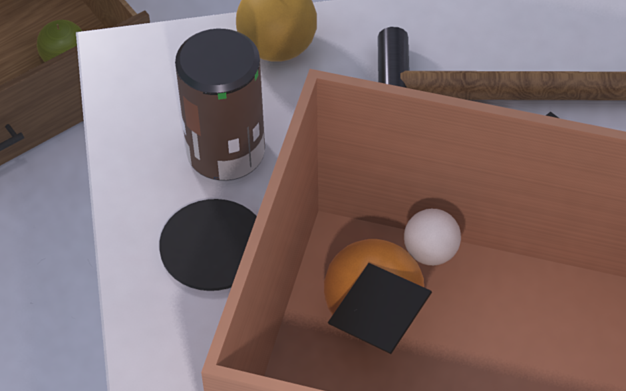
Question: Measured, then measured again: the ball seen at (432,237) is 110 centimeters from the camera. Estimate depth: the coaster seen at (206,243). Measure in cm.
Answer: 118.9

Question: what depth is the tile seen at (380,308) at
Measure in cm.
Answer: 106.4

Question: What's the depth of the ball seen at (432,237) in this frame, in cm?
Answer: 110

